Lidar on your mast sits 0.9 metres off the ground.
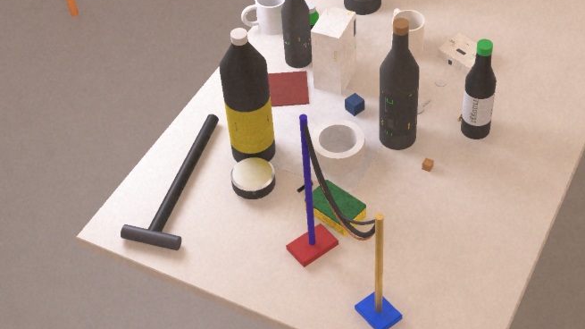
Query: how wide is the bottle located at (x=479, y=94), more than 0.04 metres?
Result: yes
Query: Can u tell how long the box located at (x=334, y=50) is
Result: approx. 0.18 metres
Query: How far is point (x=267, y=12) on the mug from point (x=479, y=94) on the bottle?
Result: approx. 0.55 metres
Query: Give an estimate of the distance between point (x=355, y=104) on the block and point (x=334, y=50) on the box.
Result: approx. 0.12 metres
